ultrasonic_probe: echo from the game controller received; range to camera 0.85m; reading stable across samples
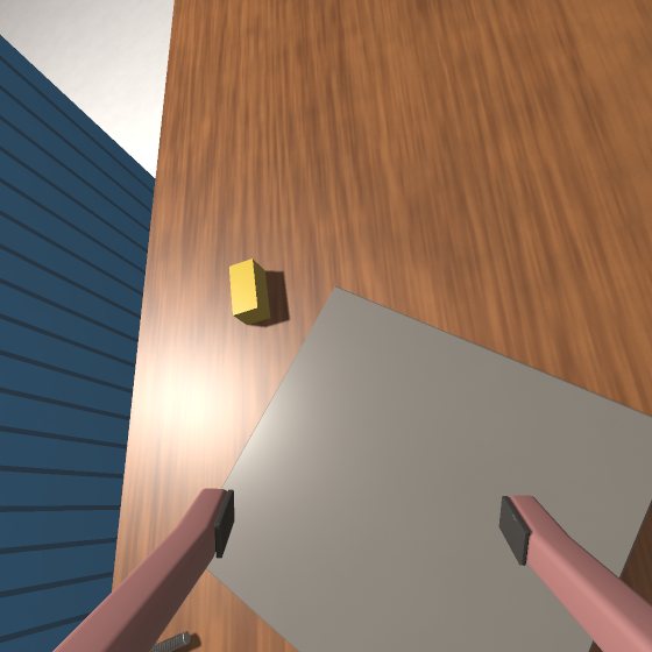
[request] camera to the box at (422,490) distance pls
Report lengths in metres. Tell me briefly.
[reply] I'd say 0.226m.
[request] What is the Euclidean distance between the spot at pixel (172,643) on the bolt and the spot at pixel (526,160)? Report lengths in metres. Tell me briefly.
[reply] Close to 0.424m.
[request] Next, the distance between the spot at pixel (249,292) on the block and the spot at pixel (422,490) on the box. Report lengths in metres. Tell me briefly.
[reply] The distance is about 0.207m.
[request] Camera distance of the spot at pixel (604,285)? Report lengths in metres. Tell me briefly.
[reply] It's roughly 0.3m from the lens.
